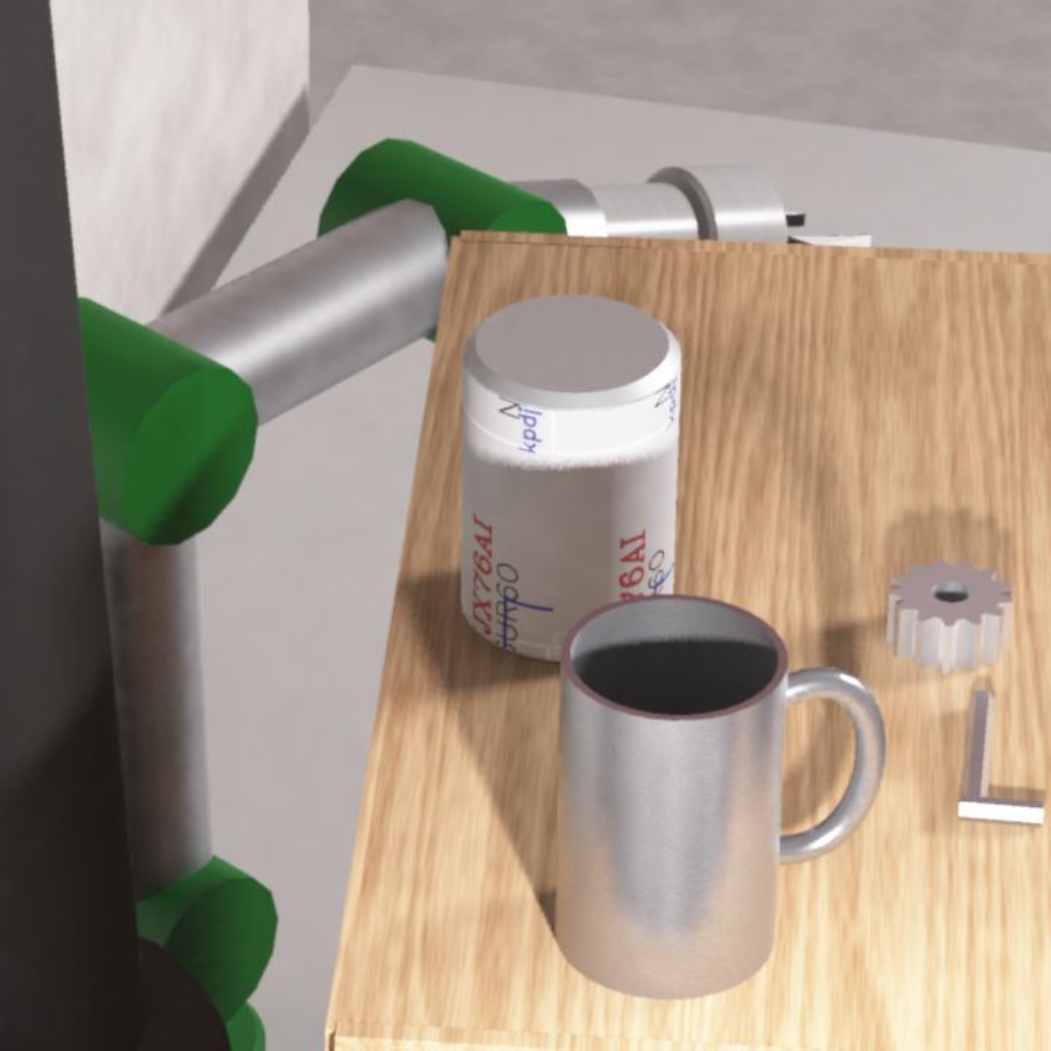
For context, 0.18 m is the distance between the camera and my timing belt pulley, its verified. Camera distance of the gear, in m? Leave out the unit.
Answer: 1.8
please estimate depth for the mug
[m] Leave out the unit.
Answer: 1.6
